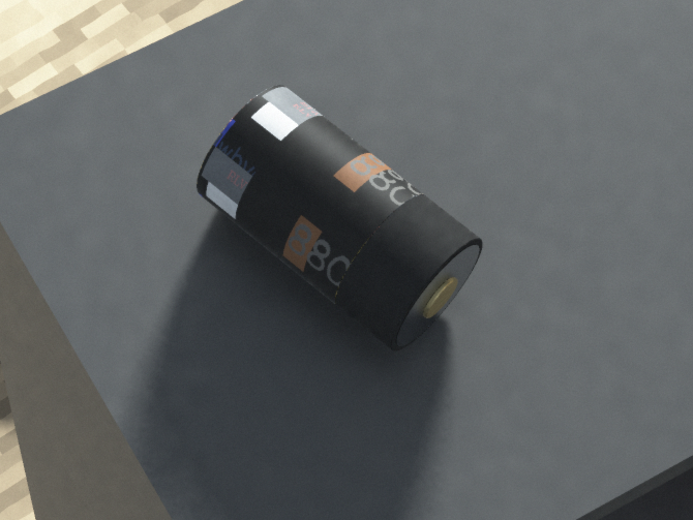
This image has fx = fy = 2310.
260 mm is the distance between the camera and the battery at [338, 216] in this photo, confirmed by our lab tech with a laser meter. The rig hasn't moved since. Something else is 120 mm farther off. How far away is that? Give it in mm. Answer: 380
